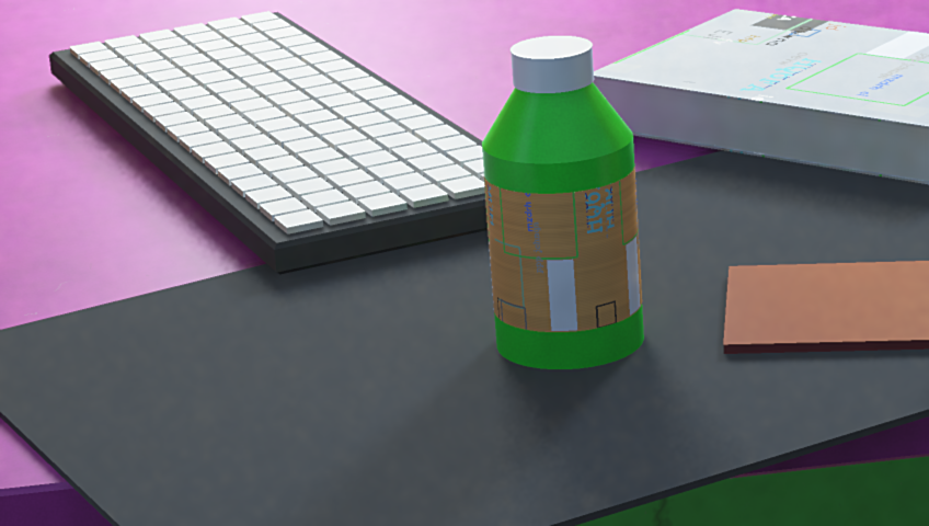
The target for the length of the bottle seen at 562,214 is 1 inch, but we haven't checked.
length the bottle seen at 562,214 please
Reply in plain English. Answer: The overall length of the bottle seen at 562,214 works out to 4.9 inches.
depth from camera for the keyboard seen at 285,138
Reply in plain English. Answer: Measured from the camera, the keyboard seen at 285,138 is 49.3 inches away.
